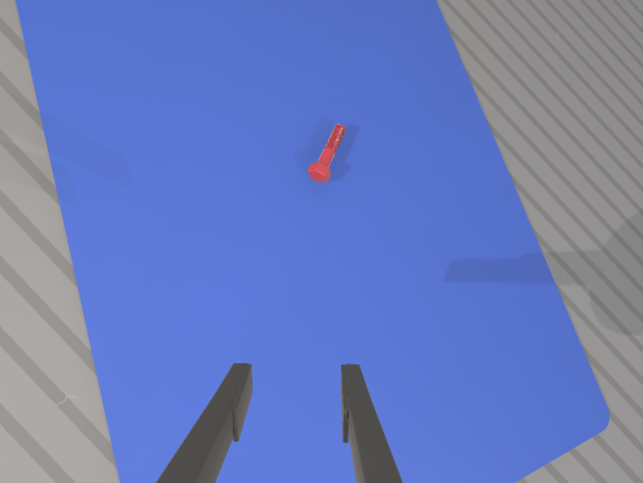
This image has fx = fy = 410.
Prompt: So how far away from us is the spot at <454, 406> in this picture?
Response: around 25.2 centimeters

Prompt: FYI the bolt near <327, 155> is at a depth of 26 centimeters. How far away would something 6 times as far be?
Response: 156 centimeters

